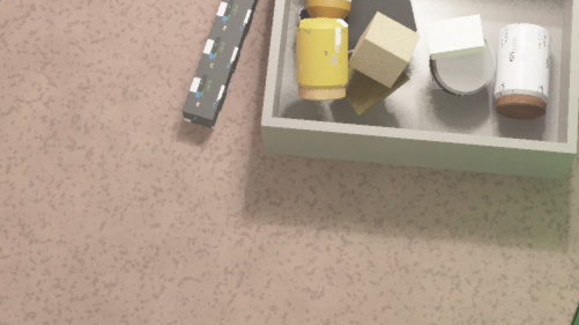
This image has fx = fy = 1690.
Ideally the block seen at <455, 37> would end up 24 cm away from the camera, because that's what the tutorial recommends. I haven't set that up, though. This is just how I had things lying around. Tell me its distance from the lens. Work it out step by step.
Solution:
Real size: about 6.9 cm
Opposite edges: (429, 41), (482, 33)
Apparent size = sqrt((482 - 429)^2 + (41 - 33)^2) = 54 px
Distance = focal length * real size / apparent size = 1690 * 6.9 / 54 = 215.9 cm
